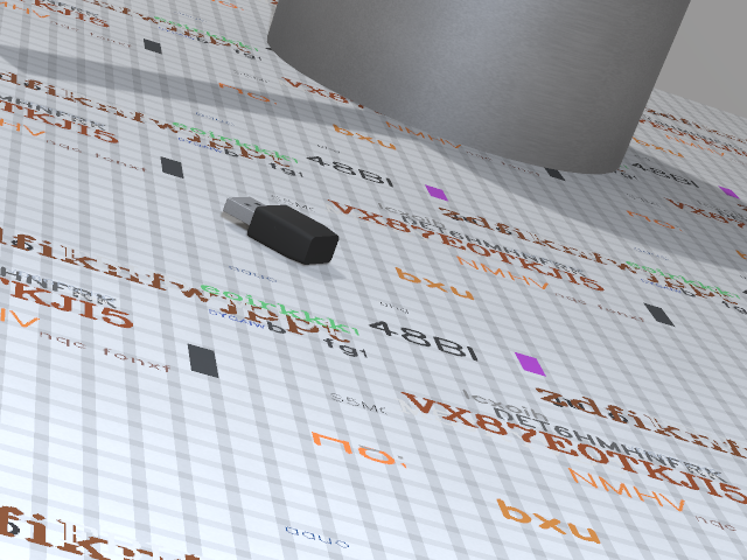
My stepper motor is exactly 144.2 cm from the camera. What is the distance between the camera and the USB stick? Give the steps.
Physical span ≈ 3.6 cm
Edge pixels: (226, 199), (331, 255)
Apparent span = √((331 - 226)² + (255 - 199)²) = 119 px
Focal length ≈ 2200 px
Depth = focal length · physical span / apparent span = 2200 · 3.6 / 119 = 66.6 cm
